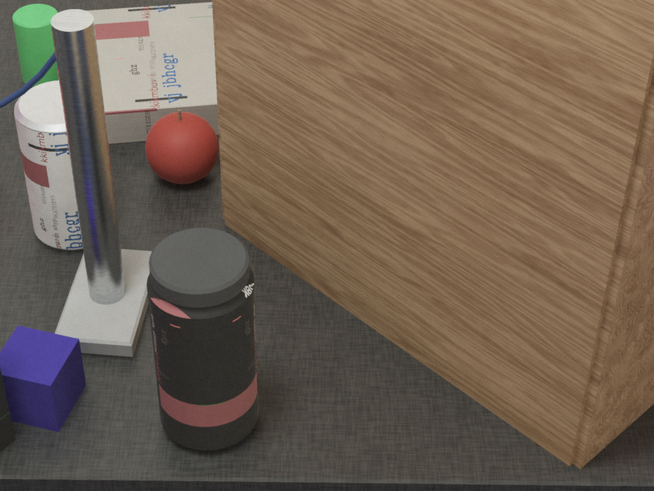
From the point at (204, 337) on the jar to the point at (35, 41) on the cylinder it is 18.6 in.
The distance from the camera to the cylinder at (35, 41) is 46.6 in.
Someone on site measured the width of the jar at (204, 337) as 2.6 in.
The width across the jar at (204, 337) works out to 2.6 in.
